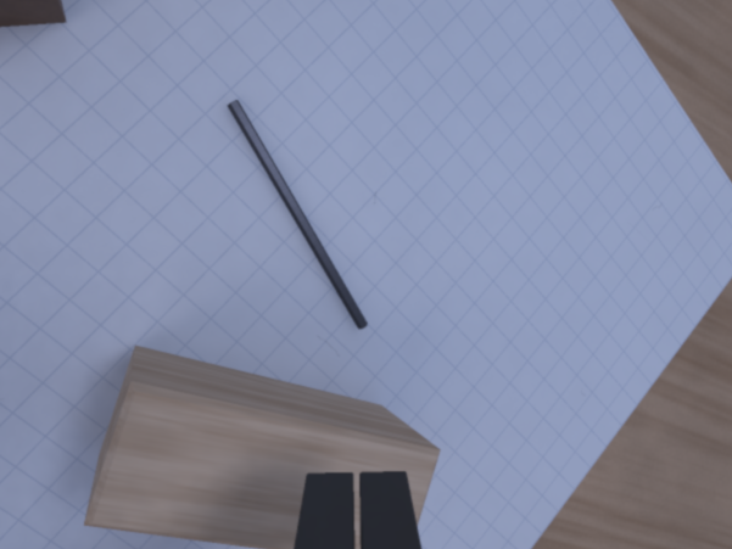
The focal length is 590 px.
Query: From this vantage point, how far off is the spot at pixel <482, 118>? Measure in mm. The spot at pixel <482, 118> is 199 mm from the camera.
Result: 199 mm
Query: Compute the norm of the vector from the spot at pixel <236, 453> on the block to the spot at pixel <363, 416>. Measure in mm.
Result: 42 mm
